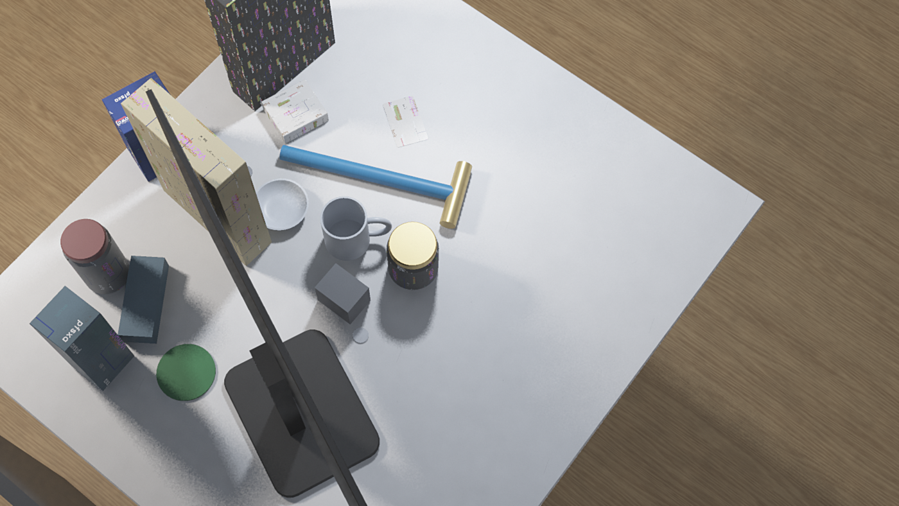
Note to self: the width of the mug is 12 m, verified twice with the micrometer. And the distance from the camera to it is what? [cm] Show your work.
12 m can't be right, so I'll go by the picture.
Physical span ≈ 8.5 cm
Edges: (325, 245), (365, 211)
Span in the image = √((365 − 325)² + (245 − 211)²) = 52 px
Focal length ≈ 1150 px
Distance = focal length × physical span ÷ span in the image = 1150 × 8.5 ÷ 52 = 188.0 cm
